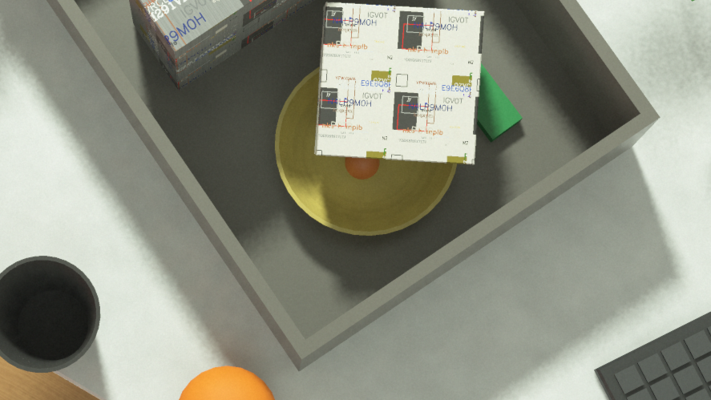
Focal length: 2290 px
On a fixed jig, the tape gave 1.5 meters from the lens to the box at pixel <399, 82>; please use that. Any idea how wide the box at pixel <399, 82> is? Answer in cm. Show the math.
Depth = 150.0 cm, as given
Edge pixels: (319, 78), (478, 88)
Span in the image = √((478 - 319)² + (88 - 78)²) = 159 px
Actual span = depth · span in the image / focal length = 150.0 · 159 / 2290 = 10.4 cm
